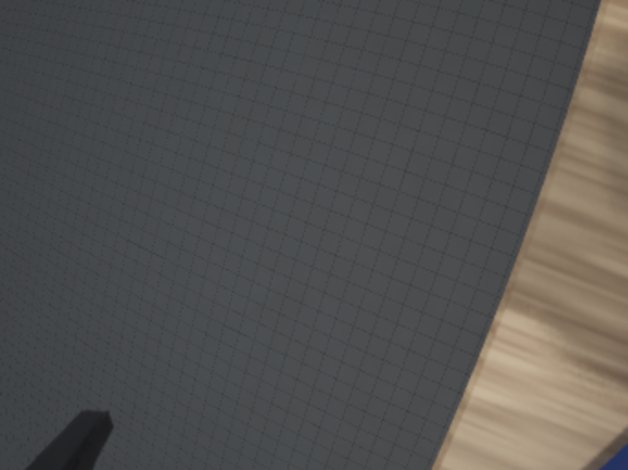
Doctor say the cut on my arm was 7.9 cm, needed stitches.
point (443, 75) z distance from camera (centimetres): 83
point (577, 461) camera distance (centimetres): 12.9
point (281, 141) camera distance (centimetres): 94.8
